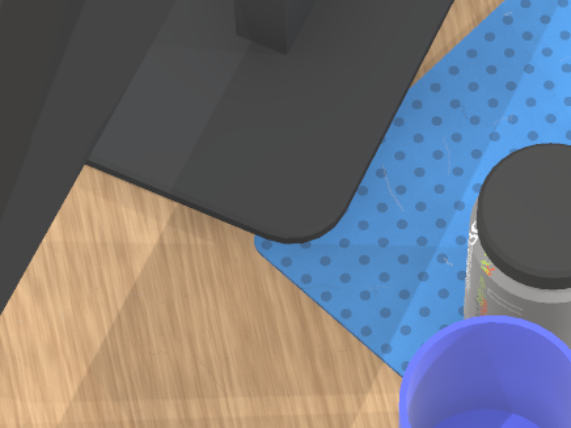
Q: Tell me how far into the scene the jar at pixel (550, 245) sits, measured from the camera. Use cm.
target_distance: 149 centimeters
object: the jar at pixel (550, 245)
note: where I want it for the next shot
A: 120 centimeters.
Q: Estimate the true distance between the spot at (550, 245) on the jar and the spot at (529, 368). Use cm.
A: Around 6 centimeters, point to point.
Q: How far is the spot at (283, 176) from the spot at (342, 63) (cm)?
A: Looks like 6 centimeters.
